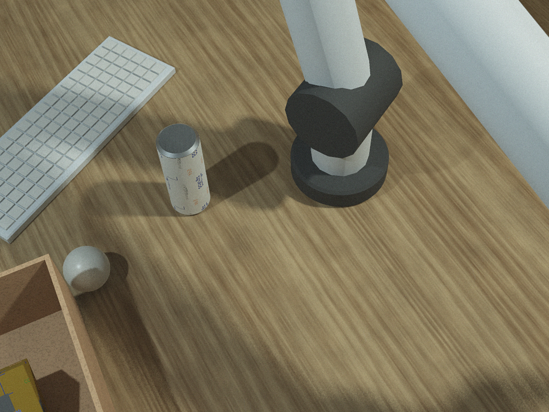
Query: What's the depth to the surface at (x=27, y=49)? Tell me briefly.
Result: Roughly 114.5 cm from the viewpoint.
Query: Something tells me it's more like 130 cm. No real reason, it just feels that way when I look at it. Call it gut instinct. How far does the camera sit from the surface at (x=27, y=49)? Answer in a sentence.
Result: I'd say 114.5 cm.
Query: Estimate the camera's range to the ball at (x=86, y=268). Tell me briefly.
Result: 86.6 cm, roughly.
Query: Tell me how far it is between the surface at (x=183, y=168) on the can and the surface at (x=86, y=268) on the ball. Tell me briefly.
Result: Close to 16.7 cm.
